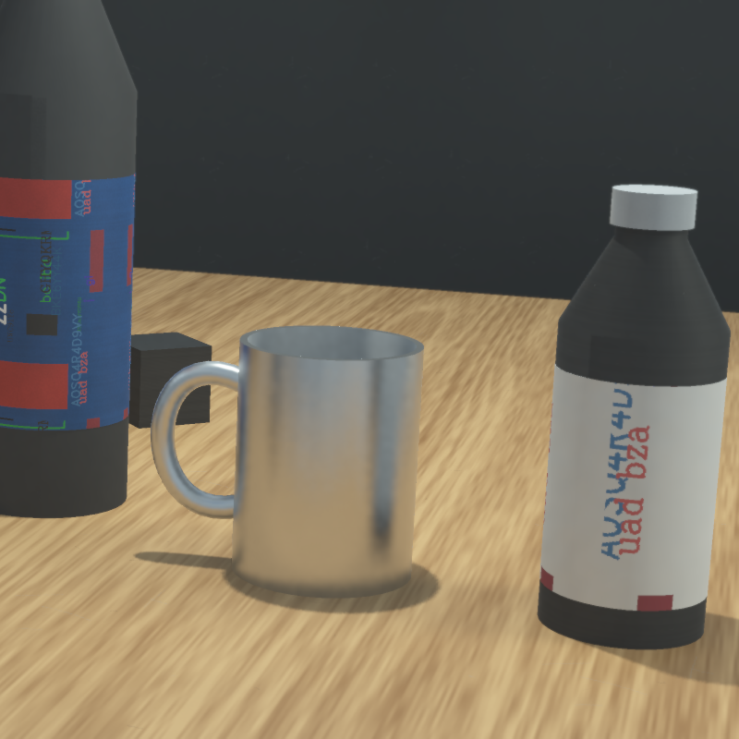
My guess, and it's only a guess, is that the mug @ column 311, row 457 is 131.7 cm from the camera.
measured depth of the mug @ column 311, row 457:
73.9 cm
